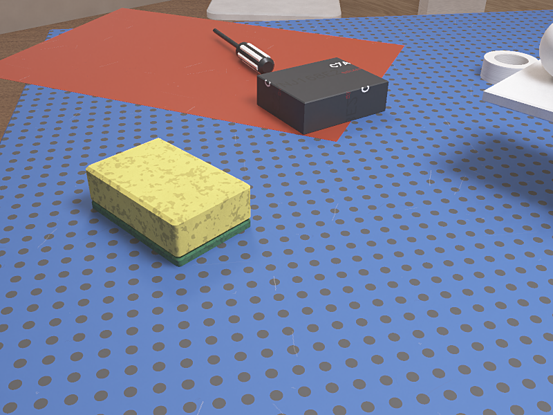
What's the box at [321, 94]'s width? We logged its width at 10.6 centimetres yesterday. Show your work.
Physical size = 10.6 cm (your figure)
So the width is 10.6 cm.
